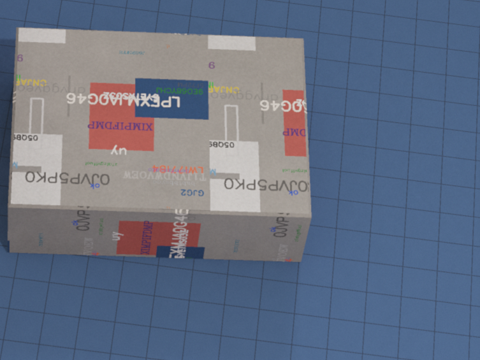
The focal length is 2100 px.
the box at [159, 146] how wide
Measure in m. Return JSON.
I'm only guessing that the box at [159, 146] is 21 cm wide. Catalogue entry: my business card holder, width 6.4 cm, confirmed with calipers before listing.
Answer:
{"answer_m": 0.087}
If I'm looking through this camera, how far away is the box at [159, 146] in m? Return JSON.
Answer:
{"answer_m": 0.618}
